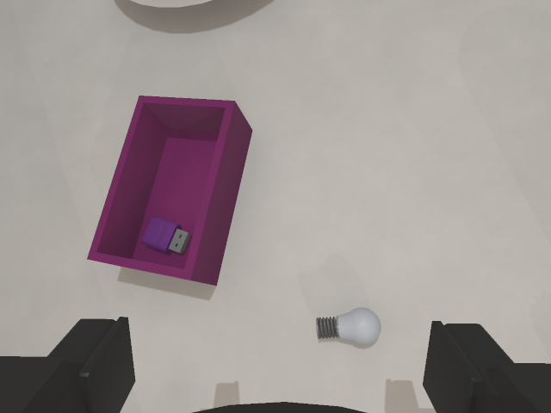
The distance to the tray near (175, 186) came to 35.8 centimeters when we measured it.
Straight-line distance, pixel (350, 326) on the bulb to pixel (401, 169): 13.8 centimeters.
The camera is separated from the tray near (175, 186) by 35.8 centimeters.
